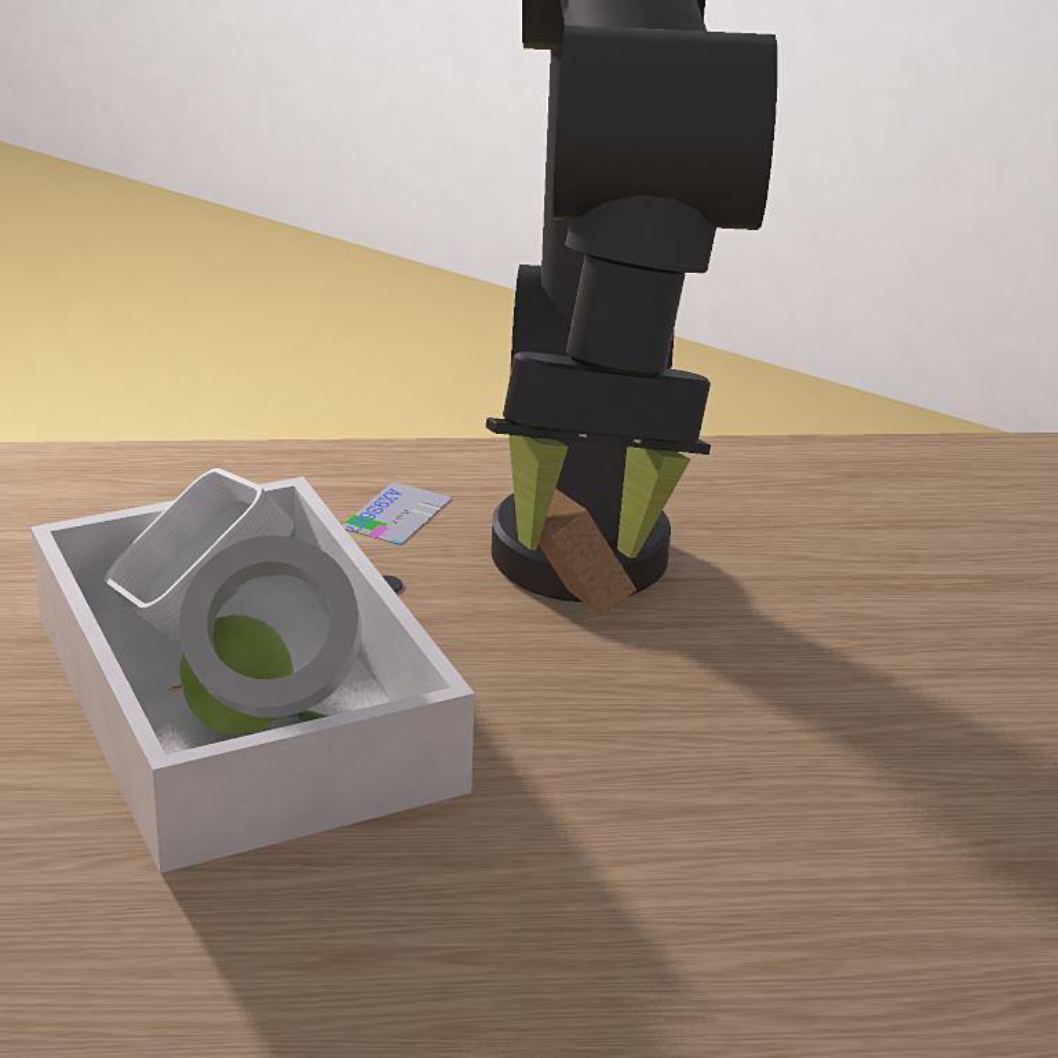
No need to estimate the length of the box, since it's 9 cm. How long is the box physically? The longest visible dimension of the box is 9 cm.
